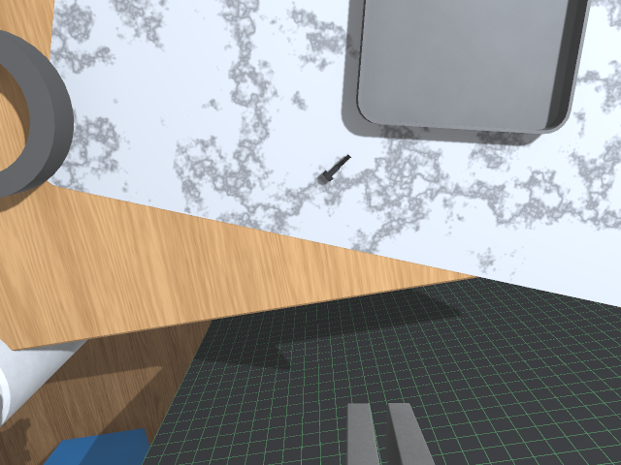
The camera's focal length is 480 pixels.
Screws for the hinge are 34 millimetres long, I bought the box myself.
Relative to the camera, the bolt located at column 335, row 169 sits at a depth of 313 millimetres.
